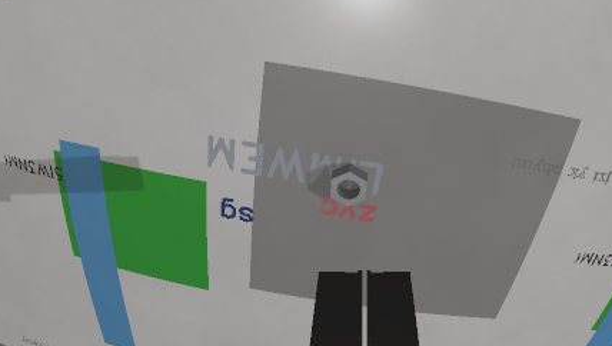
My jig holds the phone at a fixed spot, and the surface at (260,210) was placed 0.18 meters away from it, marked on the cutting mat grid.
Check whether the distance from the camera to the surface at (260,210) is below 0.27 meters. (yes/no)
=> Yes.
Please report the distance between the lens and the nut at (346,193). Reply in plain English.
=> It's 0.17 meters away.
